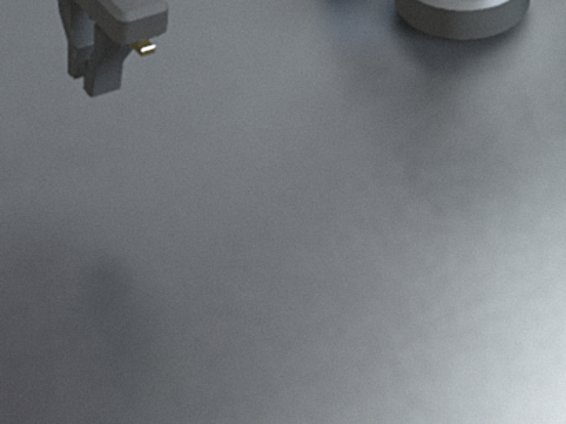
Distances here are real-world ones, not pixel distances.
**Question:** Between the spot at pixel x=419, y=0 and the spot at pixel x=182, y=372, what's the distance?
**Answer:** 0.38 m

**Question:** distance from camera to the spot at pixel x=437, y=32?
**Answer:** 1.97 m

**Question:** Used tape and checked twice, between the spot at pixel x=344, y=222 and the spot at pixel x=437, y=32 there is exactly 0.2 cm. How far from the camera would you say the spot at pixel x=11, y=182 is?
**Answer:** 1.87 m

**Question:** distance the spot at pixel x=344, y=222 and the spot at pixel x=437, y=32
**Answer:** Roughly 0.2 m. The 0.2 cm figure must have the wrong number or unit.

